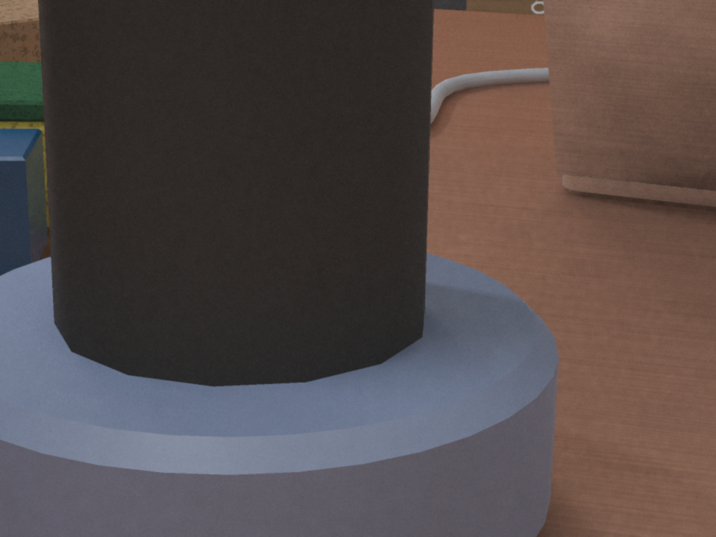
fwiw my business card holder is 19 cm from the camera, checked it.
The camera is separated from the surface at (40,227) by 41 cm.
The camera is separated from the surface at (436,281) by 29 cm.
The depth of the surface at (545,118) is 59 cm.
